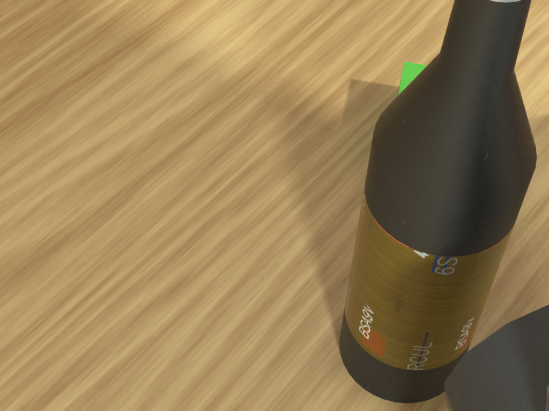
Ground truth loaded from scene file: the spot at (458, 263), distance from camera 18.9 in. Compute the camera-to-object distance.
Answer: The depth is 18.9 in.
